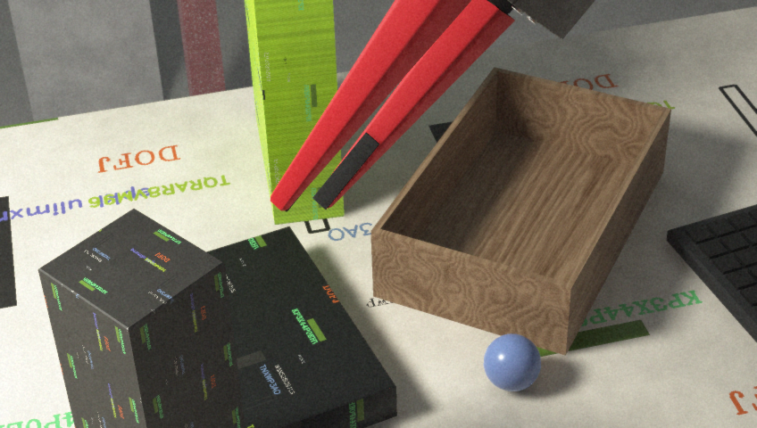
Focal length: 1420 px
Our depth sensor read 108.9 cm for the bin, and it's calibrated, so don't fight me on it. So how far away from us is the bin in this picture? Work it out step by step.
Depth ≈ 108.9 cm, as given
Answer: 108.9 cm
